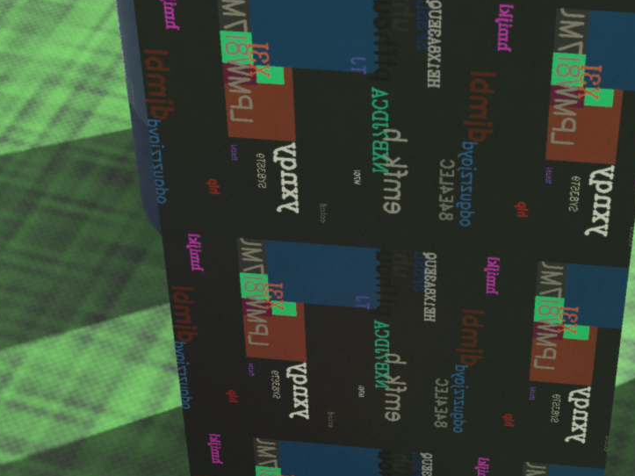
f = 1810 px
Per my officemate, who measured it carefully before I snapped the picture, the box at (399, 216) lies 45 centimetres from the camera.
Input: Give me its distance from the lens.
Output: 45 centimetres, as you mentioned.
